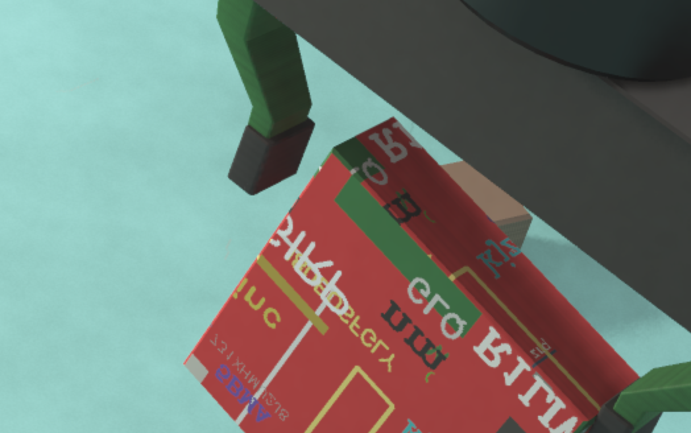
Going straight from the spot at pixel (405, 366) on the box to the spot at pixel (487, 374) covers 0.024 m.
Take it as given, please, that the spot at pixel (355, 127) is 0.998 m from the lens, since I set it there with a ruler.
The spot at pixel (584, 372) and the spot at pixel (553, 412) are 0.013 m apart.
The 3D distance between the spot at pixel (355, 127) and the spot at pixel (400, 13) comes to 0.459 m.
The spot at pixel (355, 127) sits 0.998 m from the camera.
